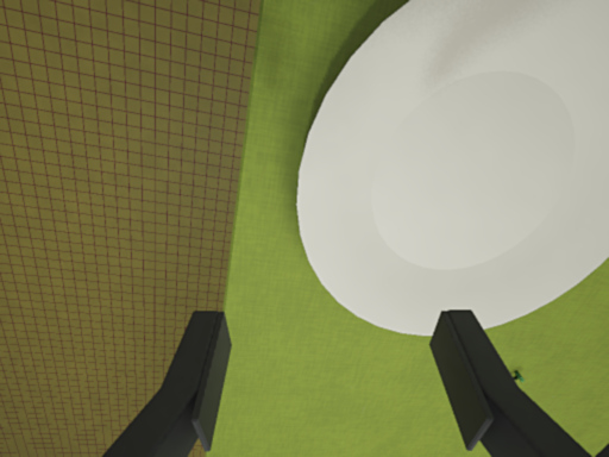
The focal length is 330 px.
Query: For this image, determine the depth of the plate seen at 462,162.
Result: 23.6 cm.
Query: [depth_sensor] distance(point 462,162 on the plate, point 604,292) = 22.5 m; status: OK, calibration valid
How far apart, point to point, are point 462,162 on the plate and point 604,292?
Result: About 22.5 cm, going by the photo. Is 22.5 m a typo?
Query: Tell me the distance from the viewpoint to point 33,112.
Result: 88.4 cm.
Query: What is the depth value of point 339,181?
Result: 22.3 cm.
